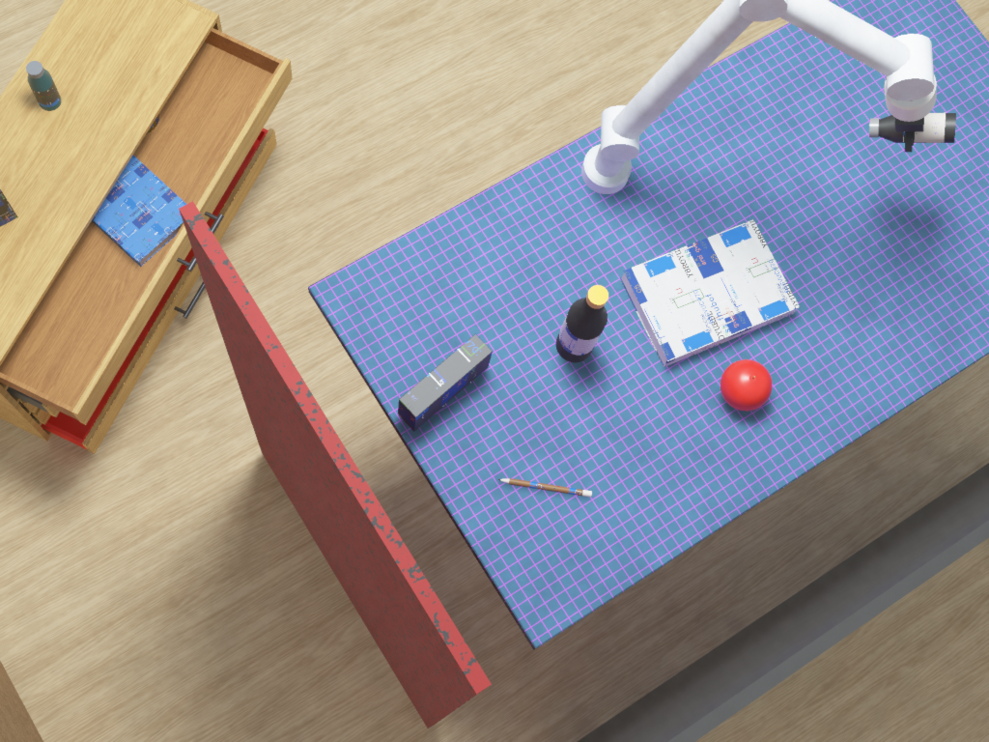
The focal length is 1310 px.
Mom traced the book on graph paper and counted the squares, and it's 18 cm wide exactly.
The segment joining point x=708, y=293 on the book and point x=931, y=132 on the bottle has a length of 44 cm.
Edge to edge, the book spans 18 cm.
